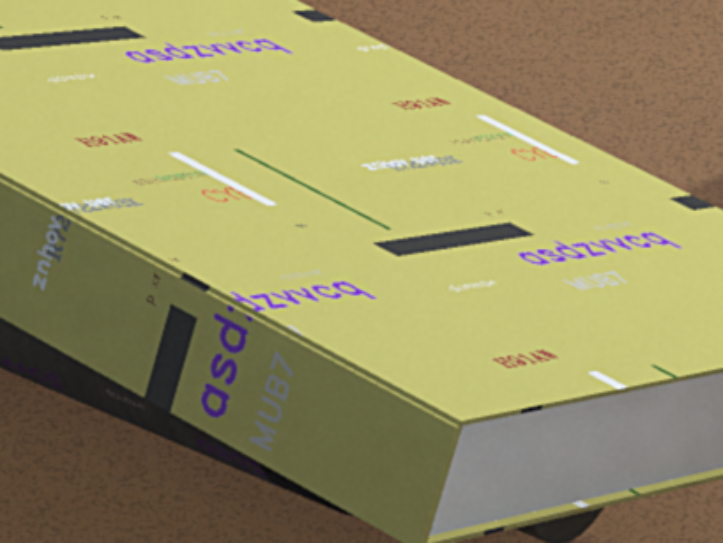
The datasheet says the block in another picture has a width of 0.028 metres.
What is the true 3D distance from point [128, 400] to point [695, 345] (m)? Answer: 0.141 metres
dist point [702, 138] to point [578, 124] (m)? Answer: 0.028 metres
